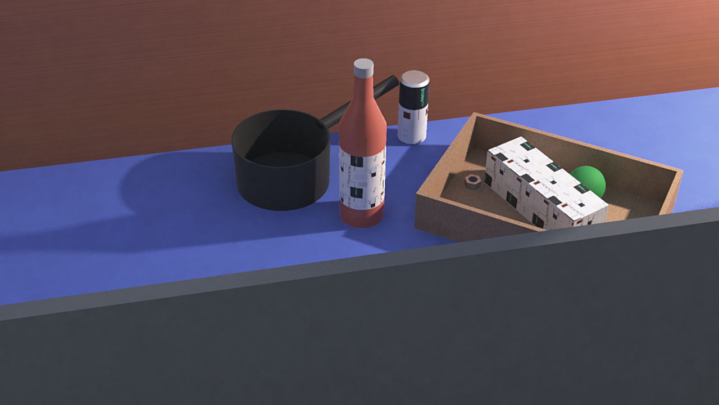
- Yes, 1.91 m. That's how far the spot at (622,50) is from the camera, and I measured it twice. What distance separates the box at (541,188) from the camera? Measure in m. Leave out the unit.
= 1.53
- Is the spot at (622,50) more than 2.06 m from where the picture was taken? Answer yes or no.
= No.
